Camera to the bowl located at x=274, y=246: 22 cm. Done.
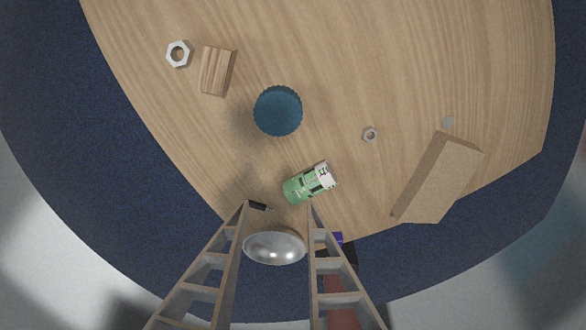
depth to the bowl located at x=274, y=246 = 22 cm
